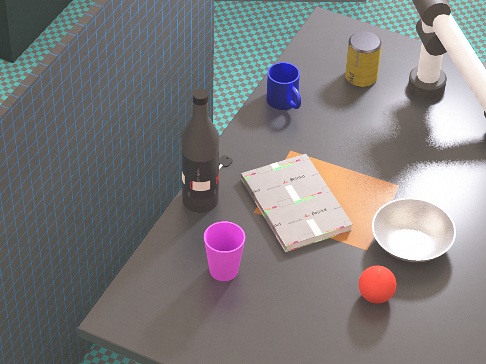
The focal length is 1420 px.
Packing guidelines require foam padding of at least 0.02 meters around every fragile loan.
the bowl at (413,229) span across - 0.17 meters
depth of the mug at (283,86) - 3.11 meters
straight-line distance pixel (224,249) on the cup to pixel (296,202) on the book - 0.21 meters
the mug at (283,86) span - 0.11 meters
